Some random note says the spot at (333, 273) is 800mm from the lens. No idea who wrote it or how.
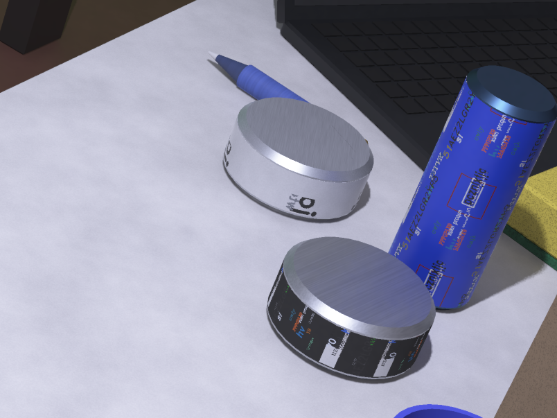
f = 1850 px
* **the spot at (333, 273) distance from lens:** 965mm
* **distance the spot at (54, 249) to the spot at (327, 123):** 217mm
